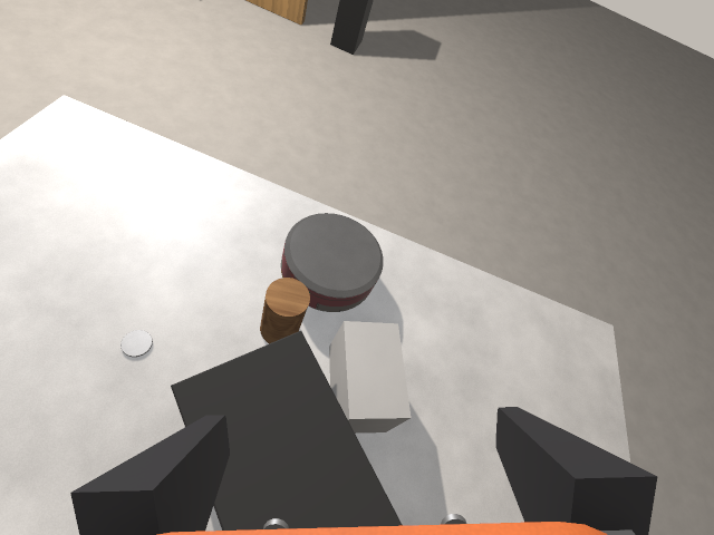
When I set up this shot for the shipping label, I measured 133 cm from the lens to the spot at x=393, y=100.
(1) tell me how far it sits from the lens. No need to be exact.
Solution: 133 cm.
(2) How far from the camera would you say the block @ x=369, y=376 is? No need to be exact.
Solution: 19 cm.
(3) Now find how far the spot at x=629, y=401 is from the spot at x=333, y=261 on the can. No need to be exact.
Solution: 101 cm.
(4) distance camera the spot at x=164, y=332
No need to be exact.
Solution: 21 cm.
